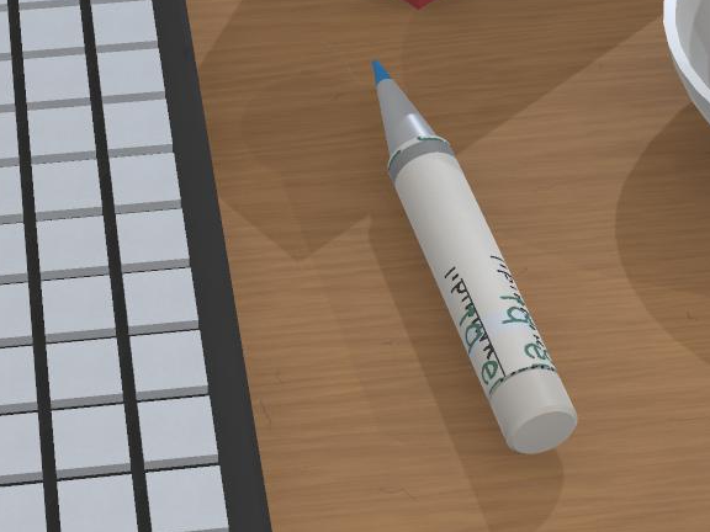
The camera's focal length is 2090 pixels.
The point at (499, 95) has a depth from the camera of 55.6 cm.
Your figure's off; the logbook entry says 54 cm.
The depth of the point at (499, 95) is 54 cm.
